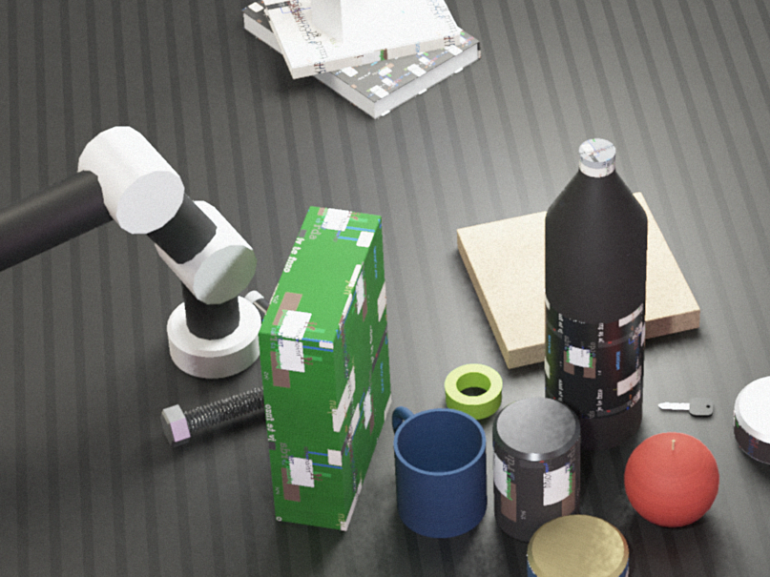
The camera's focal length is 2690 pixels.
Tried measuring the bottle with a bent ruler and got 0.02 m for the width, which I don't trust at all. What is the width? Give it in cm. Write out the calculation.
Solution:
Distance ≈ 229.4 cm
Edge pixels: (545, 294), (645, 294)
Span in the image = 645 - 545 = 100 px
Actual span = distance × span in the image / focal length = 229.4 × 100 / 2690 = 8.5 cm
